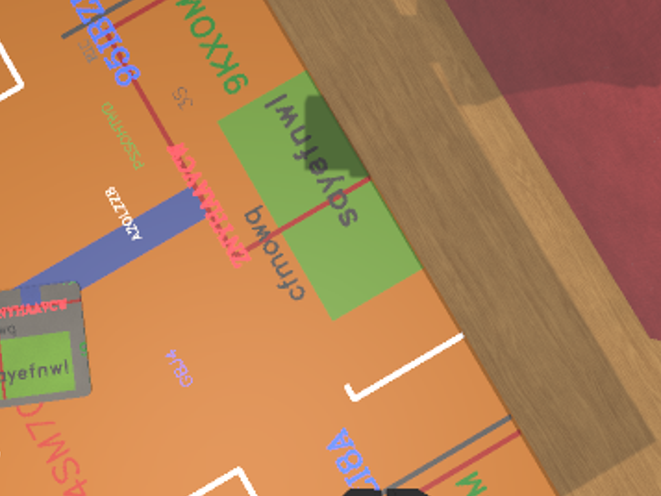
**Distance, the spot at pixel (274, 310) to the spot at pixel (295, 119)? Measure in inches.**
3.6

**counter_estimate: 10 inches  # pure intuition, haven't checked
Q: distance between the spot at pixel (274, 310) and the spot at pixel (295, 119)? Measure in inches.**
3.6

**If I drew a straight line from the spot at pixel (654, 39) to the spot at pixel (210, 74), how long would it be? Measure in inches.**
17.3

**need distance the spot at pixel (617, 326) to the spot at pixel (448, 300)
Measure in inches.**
10.3

